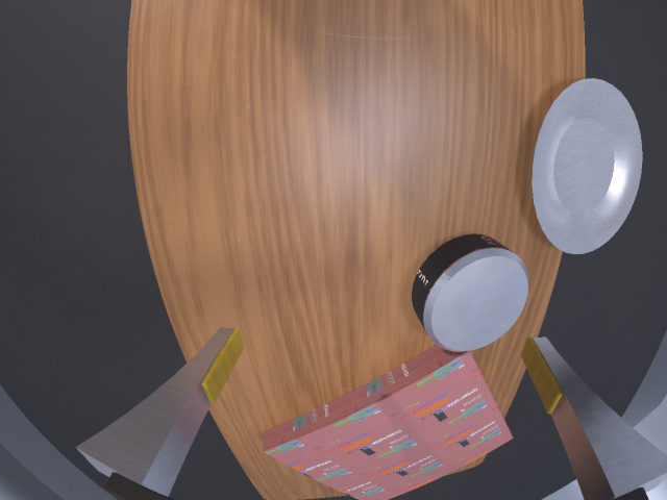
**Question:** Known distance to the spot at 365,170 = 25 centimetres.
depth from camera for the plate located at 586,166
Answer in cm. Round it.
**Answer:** 25 centimetres.

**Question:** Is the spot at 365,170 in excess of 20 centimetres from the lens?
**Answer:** Yep.

